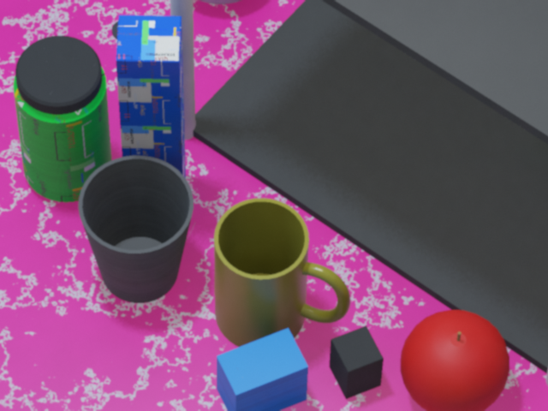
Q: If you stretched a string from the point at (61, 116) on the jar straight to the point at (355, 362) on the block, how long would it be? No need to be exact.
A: about 0.3m
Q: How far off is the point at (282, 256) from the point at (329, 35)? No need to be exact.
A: about 0.2m
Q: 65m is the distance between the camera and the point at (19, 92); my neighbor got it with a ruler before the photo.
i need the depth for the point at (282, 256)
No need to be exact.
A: about 2m
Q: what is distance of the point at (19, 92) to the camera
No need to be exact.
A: 65m can't be right. It looks like about 2m.
